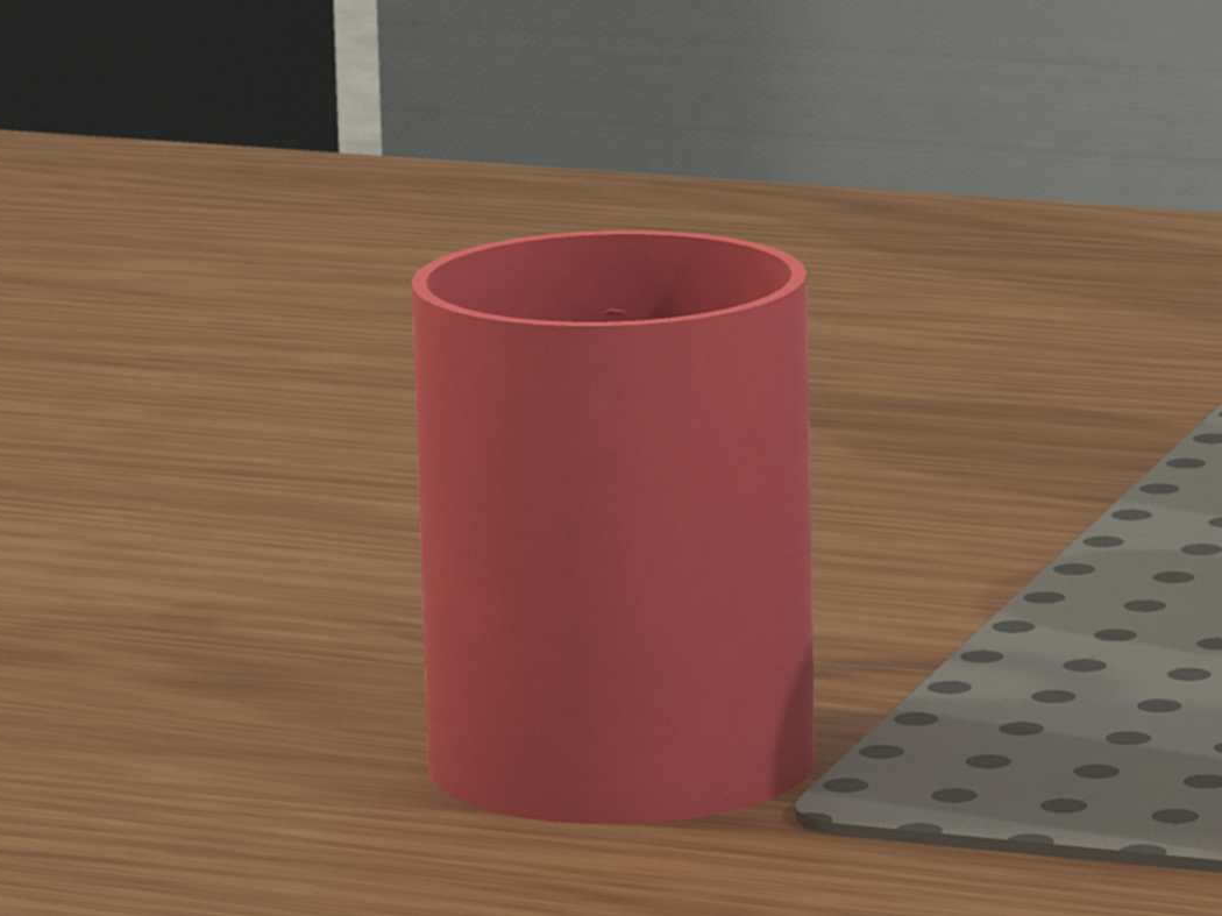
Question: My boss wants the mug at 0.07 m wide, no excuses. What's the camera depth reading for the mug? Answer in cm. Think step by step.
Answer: Actual size: about 8.2 cm
Opposite edges: (421, 530), (810, 524)
Apparent size = sqrt((810 - 421)^2 + (530 - 524)^2) = 389 px
Focal length: about 6680 px
Distance from the camera = focal length * actual size / apparent size = 6680 * 8.2 / 389 = 140.8 cm
